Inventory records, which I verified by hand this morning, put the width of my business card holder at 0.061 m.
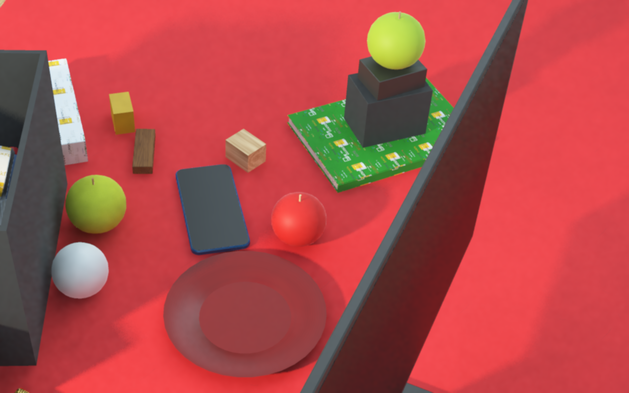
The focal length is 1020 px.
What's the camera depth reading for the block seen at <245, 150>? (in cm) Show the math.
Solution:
Actual span ~ 5.9 cm
Edges: (228, 138), (263, 162)
Span in pixels = sqrt((263 - 228)**2 + (162 - 138)**2) = 42 px
Depth = focal length * actual span / span in pixels = 1020 * 5.9 / 42 = 143.3 cm
